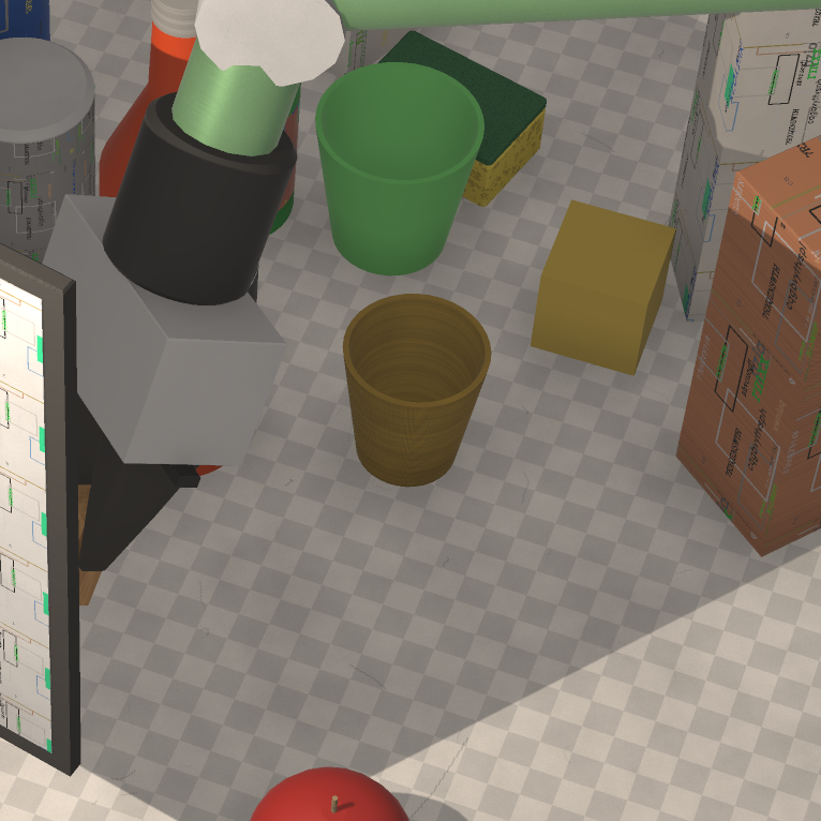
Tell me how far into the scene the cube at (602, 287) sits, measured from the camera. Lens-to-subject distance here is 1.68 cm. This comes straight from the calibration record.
I think there's been a mix-up: it looks like 1.68 m, not 1.68 cm.

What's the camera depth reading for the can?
1.67 m

